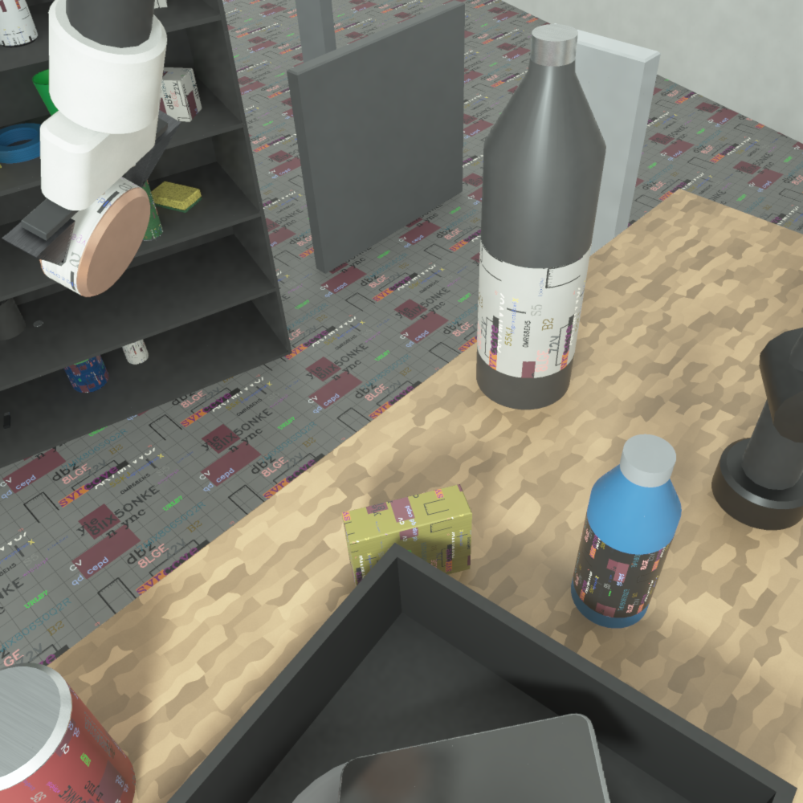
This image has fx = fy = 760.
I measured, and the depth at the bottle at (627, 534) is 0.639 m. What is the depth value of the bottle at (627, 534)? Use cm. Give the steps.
Depth ≈ 63.9 cm (from the question)
No estimate is needed, so the answer is 63.9 cm.
